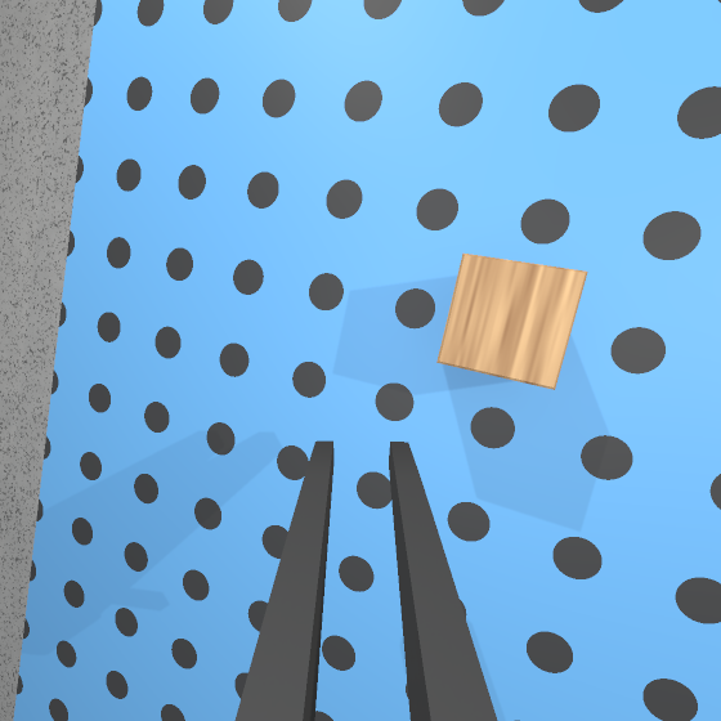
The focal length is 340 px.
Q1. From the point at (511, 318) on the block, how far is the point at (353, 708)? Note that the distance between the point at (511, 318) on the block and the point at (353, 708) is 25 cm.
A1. 25 cm

